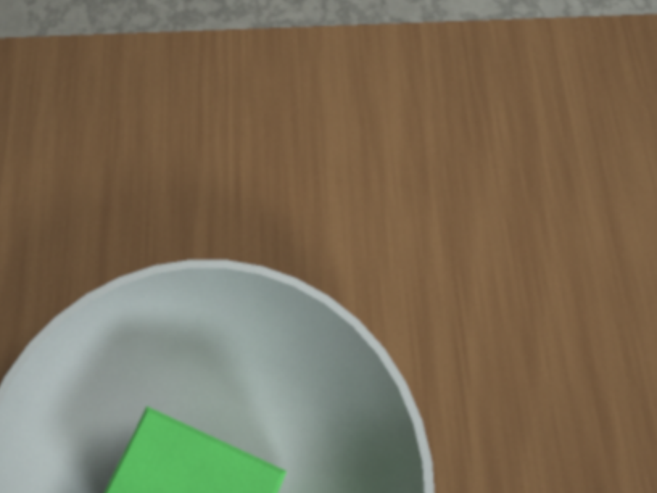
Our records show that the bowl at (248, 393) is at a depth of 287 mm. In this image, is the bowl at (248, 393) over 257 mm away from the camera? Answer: yes
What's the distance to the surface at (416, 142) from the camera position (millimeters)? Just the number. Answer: 352
